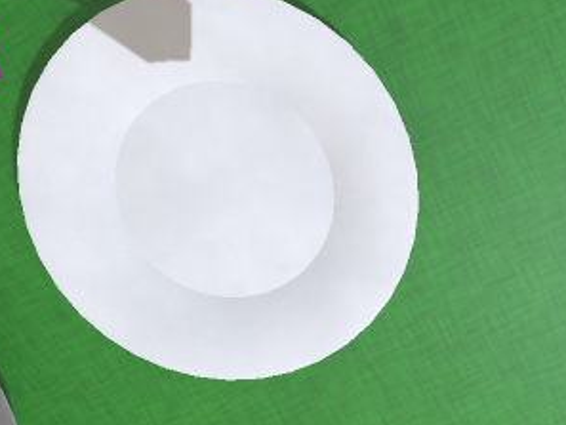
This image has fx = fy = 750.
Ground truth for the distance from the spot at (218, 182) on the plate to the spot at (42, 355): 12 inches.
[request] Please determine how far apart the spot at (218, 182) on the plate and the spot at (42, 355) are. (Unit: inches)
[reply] 12 inches
